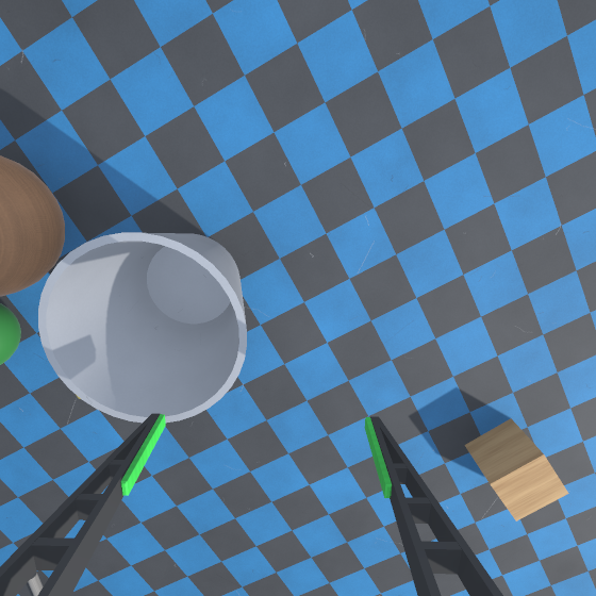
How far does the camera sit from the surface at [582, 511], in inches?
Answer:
11.2
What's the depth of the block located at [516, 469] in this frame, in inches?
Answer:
9
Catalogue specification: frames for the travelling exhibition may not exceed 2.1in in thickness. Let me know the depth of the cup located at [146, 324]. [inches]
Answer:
8.3
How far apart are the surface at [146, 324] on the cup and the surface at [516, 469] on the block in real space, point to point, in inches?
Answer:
8.9
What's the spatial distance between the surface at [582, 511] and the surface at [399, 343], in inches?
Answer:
7.7
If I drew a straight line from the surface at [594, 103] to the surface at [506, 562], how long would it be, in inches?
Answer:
12.4
